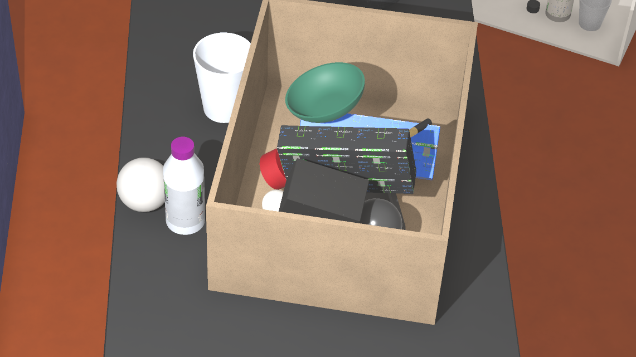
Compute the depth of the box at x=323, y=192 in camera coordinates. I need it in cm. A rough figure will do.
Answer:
196 centimetres
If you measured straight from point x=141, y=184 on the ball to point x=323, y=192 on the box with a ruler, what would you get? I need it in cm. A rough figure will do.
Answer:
27 centimetres
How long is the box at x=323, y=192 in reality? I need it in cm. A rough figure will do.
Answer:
10 centimetres
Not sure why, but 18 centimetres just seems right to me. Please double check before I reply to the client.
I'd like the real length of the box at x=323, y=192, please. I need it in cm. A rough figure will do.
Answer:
10 centimetres
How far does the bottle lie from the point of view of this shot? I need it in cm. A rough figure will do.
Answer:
204 centimetres
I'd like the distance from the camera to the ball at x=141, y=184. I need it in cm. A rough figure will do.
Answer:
208 centimetres
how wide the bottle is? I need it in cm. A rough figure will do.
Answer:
5 centimetres
